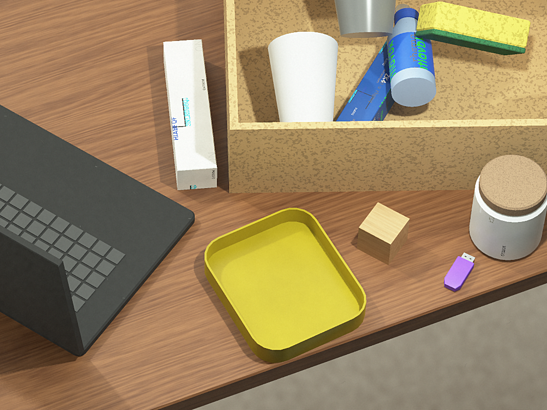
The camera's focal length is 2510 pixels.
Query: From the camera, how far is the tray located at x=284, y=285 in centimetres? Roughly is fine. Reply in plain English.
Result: It's 278 cm away.
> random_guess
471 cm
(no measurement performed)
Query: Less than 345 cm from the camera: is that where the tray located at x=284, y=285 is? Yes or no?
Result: Yes
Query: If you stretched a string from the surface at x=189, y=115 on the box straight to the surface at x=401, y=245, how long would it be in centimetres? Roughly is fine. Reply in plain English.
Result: 29 cm
